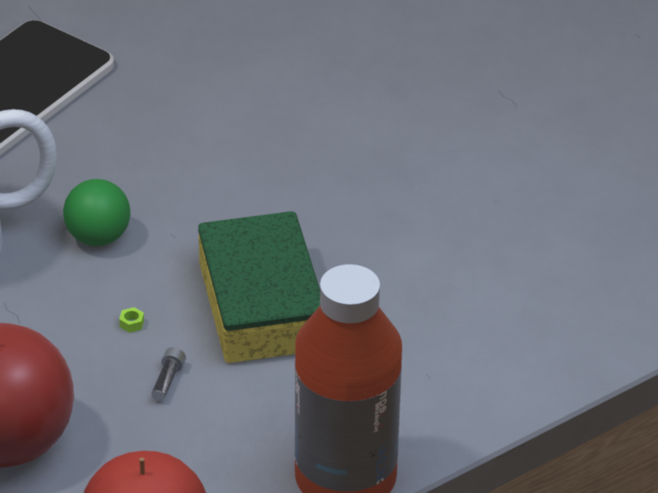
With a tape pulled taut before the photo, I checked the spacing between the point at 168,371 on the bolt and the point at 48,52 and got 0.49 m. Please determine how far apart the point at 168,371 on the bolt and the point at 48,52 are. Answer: 0.49 m
